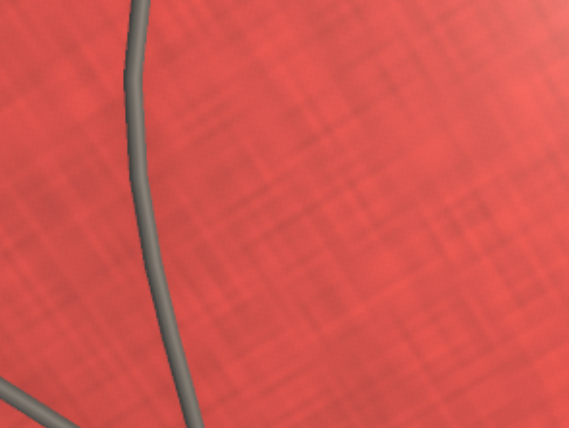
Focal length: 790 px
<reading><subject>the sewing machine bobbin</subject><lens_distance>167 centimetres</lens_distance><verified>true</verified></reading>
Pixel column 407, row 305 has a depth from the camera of 25.8 centimetres.
